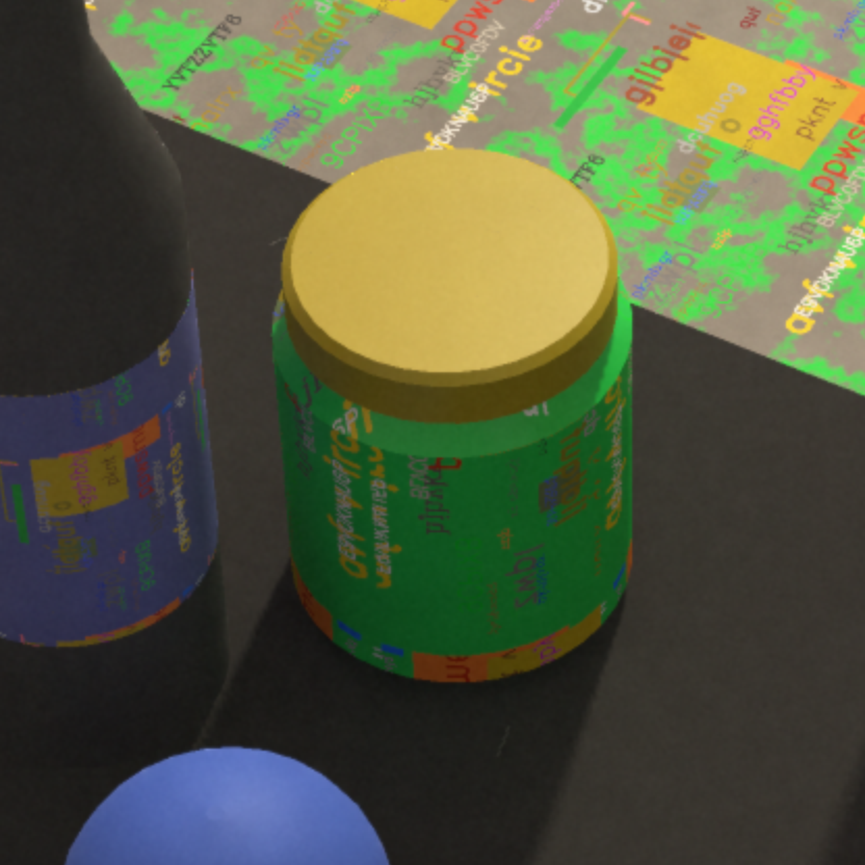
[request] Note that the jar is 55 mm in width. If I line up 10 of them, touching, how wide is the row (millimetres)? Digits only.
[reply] 550
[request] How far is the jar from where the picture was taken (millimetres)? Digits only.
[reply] 663
